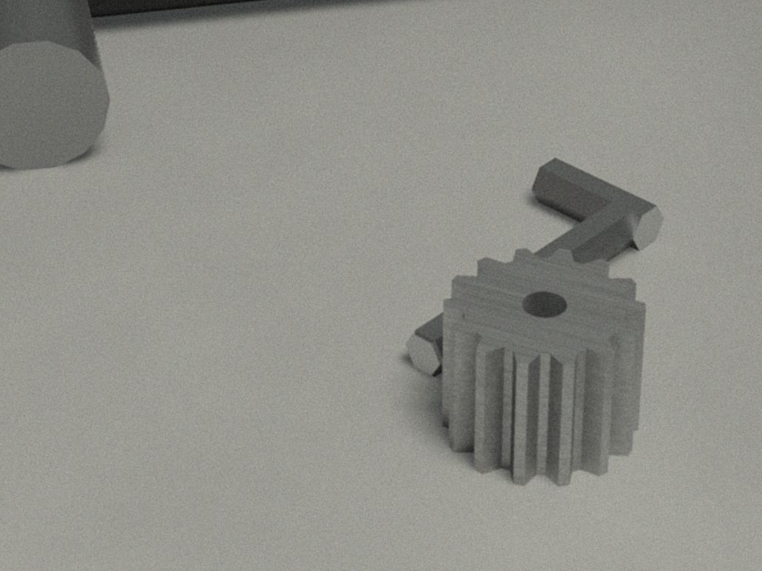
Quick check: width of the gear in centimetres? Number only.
3

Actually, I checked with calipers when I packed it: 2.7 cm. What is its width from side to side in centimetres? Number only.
2.7

